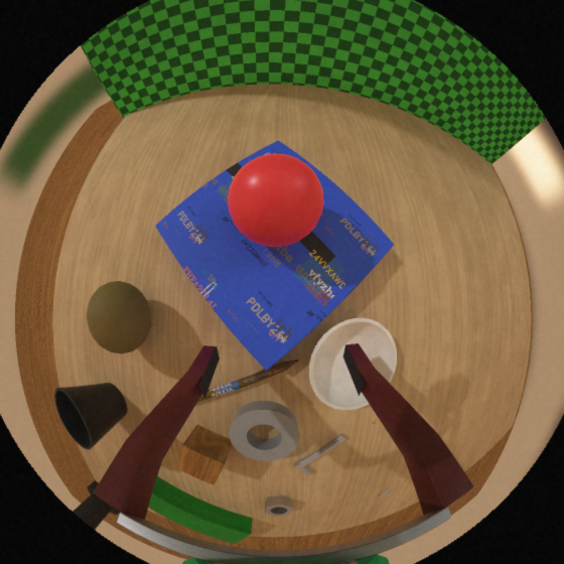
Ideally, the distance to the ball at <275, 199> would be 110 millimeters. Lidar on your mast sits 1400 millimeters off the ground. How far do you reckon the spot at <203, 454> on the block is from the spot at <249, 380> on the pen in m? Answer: 0.085 m
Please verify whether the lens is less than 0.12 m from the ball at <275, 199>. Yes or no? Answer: yes
